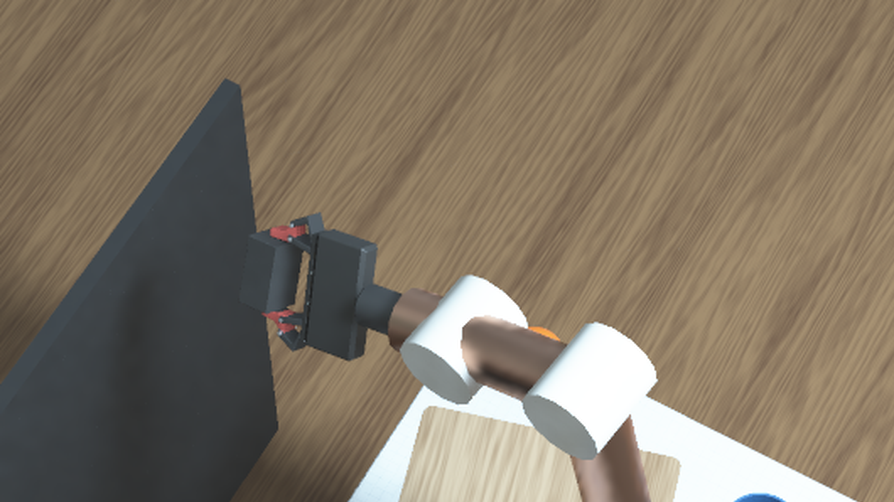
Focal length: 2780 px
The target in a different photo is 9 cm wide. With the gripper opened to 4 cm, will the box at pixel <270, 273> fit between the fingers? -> nope
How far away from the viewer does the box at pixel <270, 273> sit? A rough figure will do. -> roughly 287 cm
